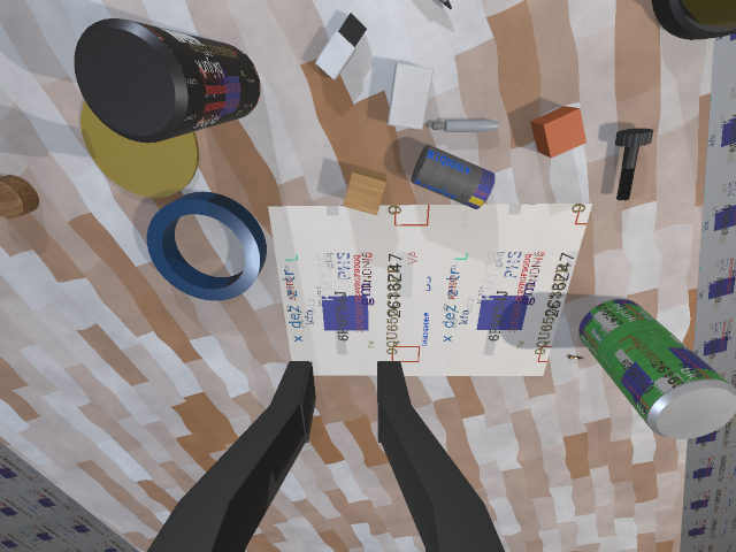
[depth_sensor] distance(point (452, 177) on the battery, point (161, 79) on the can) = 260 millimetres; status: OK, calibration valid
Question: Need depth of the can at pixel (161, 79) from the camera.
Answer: approximately 218 millimetres

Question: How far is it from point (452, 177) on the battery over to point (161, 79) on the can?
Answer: 260 millimetres

